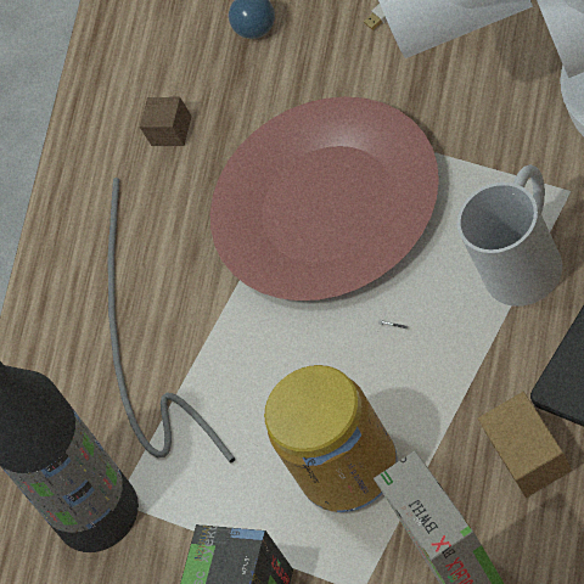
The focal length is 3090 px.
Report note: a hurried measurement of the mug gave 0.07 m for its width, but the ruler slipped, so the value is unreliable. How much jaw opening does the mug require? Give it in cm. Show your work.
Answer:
Distance ≈ 255.6 cm
Edges: (474, 261), (546, 226)
Size in the image = √((546 - 474)² + (261 - 226)²) = 80 px
Physical size = distance · size in the image / focal length = 255.6 · 80 / 3090 = 6.6 cm
